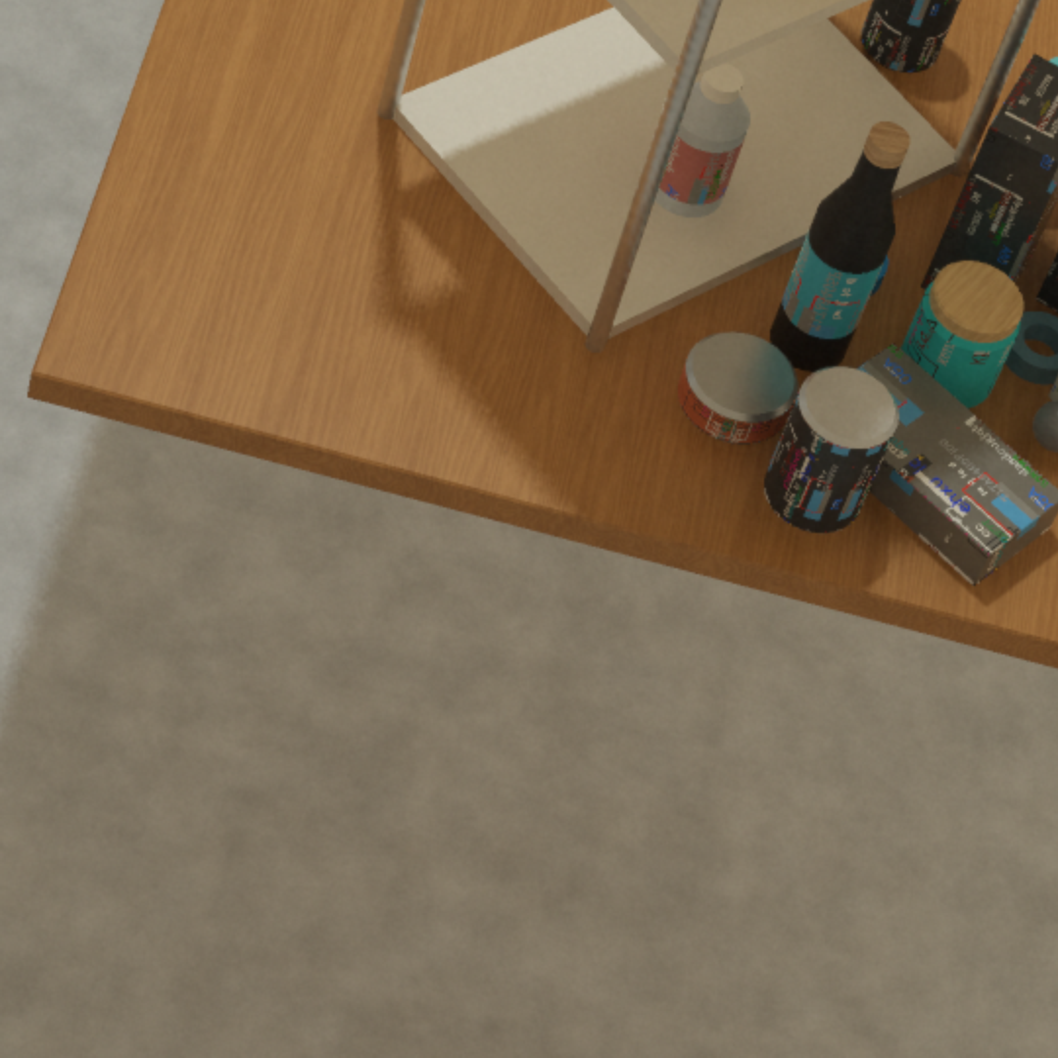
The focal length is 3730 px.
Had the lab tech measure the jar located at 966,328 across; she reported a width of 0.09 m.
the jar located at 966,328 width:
0.09 m
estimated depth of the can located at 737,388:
3.3 m
